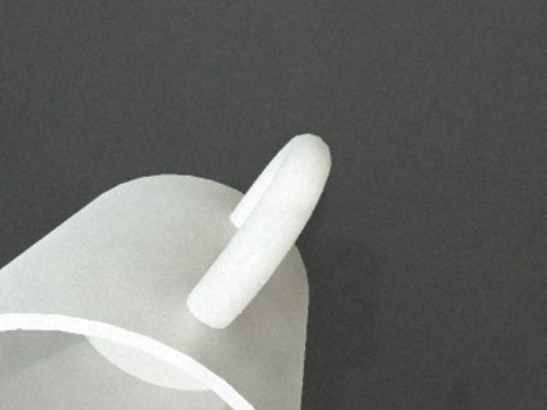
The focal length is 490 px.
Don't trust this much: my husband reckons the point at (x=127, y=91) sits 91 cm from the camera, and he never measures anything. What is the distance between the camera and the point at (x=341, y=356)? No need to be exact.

18 cm

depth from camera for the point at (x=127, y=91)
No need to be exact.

15 cm

